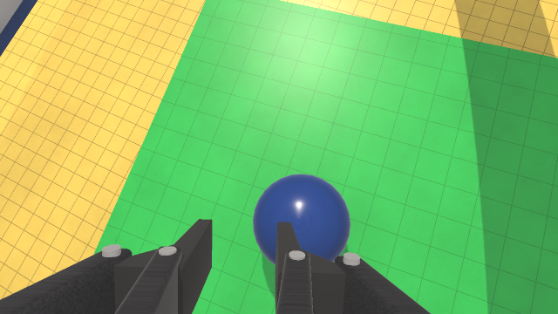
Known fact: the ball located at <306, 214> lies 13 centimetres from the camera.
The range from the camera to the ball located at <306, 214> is 13 centimetres.
